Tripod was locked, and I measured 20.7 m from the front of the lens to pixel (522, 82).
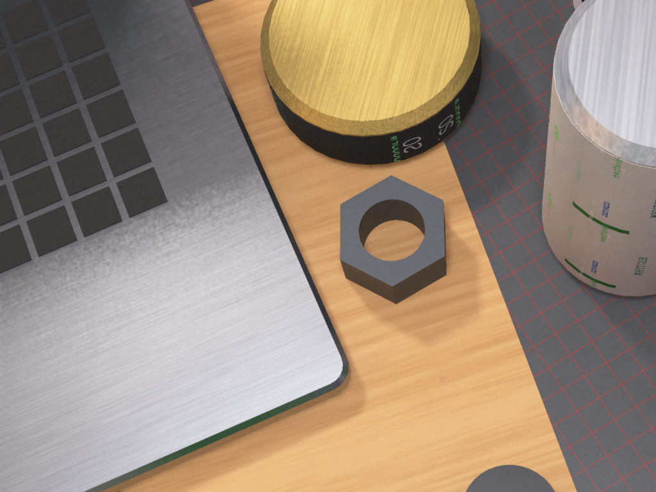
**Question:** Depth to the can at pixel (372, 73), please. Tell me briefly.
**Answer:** Close to 19.5 inches.

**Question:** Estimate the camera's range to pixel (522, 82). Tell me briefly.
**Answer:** 20.7 m can't be right. It looks like about 20.7 inches.

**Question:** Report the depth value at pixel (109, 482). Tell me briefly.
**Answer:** 18.7 inches or so.

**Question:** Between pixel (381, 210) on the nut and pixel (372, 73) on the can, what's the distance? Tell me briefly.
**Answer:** Looks like 2 inches.

